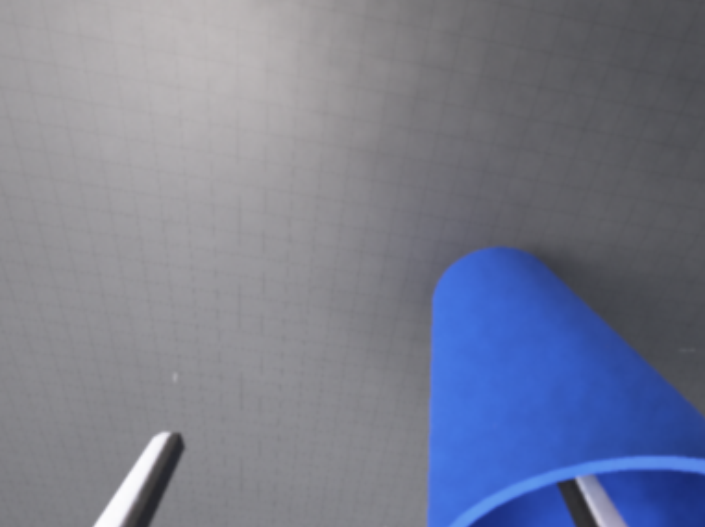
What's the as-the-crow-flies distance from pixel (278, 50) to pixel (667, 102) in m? 0.128 metres
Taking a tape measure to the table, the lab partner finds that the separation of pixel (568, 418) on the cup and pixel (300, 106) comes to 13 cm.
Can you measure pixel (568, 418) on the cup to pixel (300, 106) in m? 0.13 metres
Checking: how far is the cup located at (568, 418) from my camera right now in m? 0.077 metres
